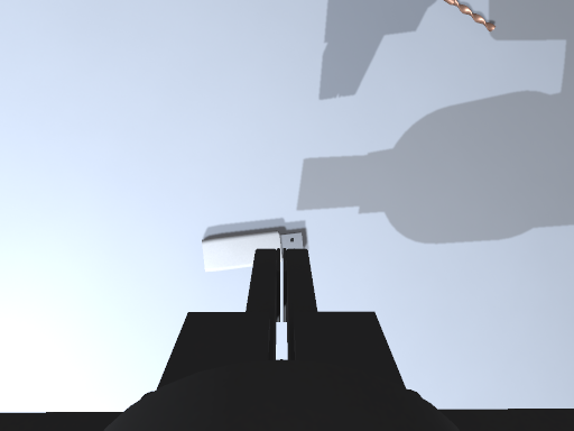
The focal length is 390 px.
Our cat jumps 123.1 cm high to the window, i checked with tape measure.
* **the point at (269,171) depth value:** 20.2 cm
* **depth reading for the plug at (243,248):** 19.2 cm
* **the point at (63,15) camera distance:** 18.2 cm
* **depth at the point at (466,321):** 22.7 cm
